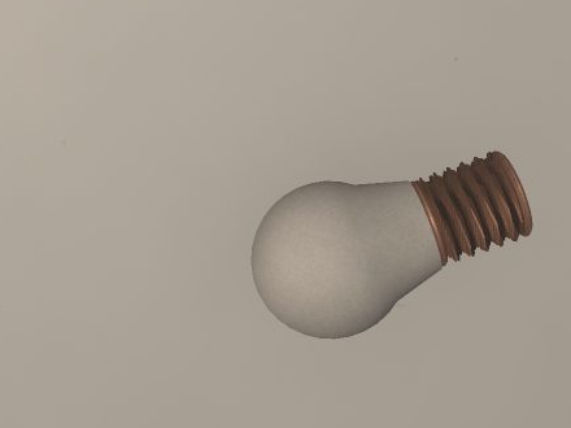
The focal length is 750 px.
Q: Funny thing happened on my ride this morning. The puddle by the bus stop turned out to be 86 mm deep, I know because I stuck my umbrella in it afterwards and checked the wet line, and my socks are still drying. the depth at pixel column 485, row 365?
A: 240 mm
